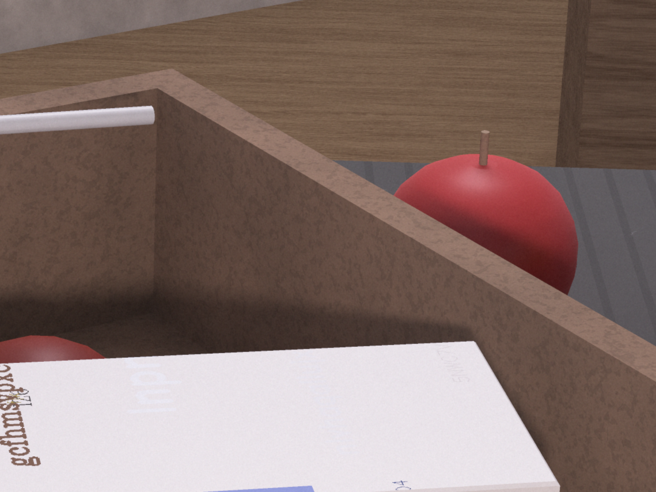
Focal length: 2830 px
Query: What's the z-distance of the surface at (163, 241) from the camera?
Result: 0.841 m
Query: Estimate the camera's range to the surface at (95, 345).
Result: 0.831 m
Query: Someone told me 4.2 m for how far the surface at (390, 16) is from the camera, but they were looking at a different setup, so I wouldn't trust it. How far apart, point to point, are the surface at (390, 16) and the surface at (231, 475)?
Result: 3.515 m
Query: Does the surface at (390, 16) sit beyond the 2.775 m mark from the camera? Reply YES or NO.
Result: YES
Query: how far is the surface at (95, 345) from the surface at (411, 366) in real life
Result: 0.186 m
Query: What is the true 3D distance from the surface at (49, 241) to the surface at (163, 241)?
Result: 0.036 m
